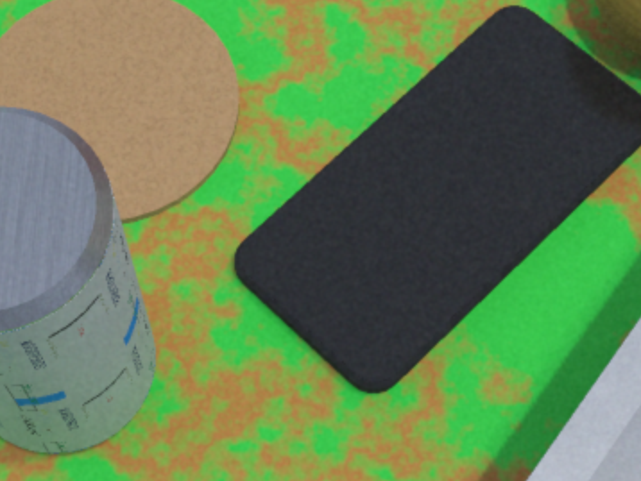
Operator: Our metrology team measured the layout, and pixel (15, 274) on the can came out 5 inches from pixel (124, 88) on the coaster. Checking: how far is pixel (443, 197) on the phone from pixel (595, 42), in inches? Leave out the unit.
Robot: 2.7
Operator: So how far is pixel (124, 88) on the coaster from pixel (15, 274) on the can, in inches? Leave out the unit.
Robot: 5
